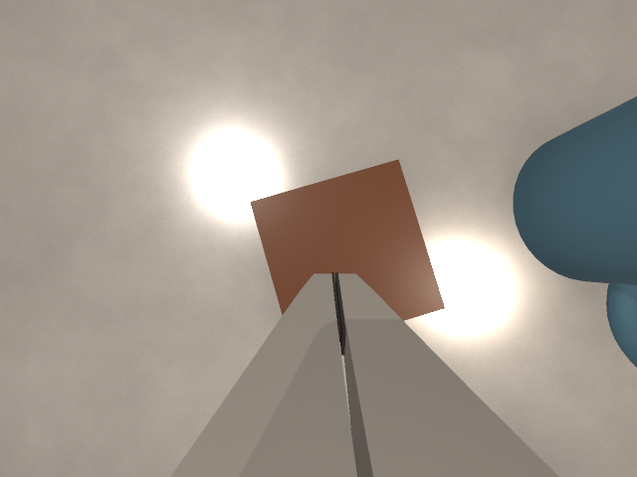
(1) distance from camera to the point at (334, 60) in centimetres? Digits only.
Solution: 16.6
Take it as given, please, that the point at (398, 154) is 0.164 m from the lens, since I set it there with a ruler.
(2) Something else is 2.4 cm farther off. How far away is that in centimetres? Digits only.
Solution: 18.8
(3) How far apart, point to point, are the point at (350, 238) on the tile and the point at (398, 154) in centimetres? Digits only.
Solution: 5
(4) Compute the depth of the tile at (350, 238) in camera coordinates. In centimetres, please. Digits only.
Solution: 15.2
